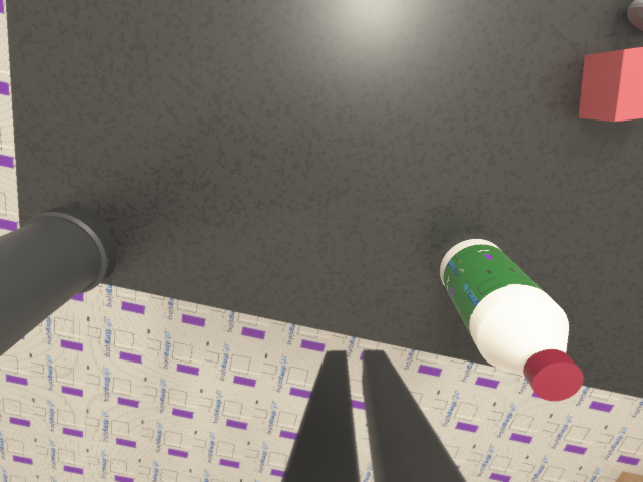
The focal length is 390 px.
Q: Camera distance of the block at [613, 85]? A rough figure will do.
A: around 12 inches
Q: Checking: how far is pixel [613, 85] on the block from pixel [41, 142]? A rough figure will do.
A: around 19 inches
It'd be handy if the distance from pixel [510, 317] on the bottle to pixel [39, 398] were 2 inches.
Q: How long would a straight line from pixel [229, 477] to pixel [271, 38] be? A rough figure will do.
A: around 77 inches
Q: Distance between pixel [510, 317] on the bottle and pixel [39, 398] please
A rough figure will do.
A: around 80 inches
